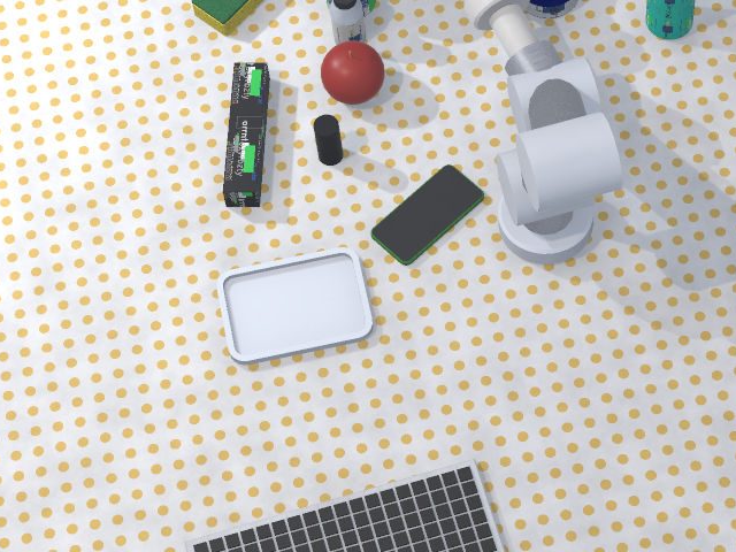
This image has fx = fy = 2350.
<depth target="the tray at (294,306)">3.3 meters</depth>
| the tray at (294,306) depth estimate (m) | 3.3 |
